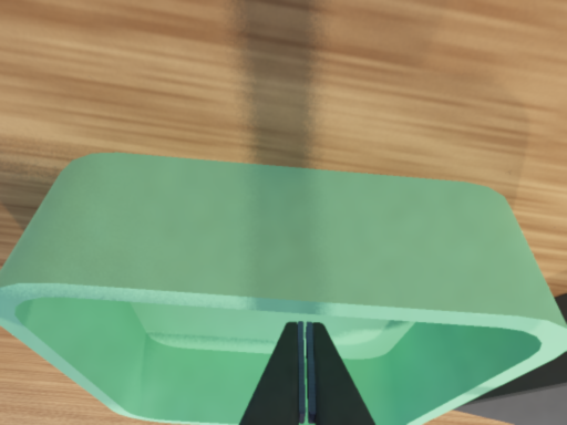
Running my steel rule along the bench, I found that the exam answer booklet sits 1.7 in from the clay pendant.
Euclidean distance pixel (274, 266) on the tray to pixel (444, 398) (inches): 3.8
